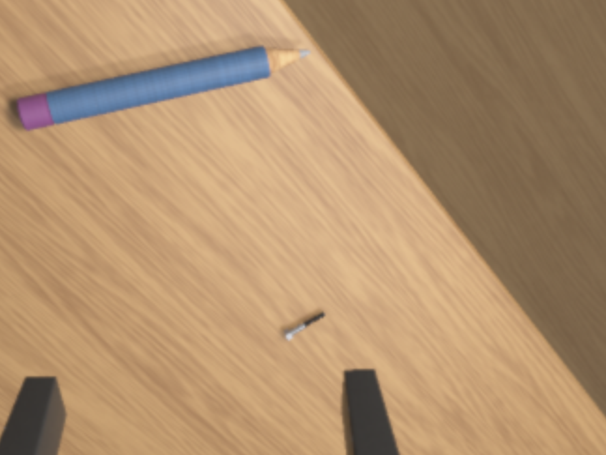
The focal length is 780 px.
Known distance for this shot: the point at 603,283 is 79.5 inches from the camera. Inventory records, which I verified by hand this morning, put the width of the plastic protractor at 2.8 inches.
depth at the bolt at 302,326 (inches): 22.7
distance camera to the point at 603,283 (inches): 79.5
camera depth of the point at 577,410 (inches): 26.8
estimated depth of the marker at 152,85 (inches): 18.8
